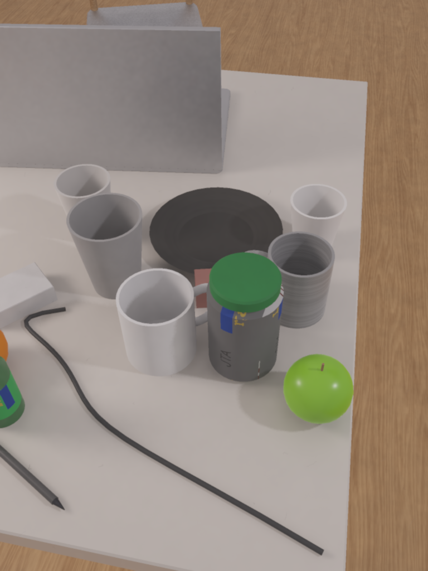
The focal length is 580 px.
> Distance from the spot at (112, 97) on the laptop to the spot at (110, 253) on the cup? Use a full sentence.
A string stretched from the spot at (110, 253) on the cup to the spot at (112, 97) on the laptop would measure 26.2 centimeters.
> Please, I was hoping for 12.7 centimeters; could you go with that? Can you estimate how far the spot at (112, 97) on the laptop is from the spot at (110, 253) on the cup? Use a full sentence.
The segment joining the spot at (110, 253) on the cup and the spot at (112, 97) on the laptop has a length of 26.2 centimeters.
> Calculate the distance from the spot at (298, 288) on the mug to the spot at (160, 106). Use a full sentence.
The vector from the spot at (298, 288) on the mug to the spot at (160, 106) has a length of 33.8 centimeters.
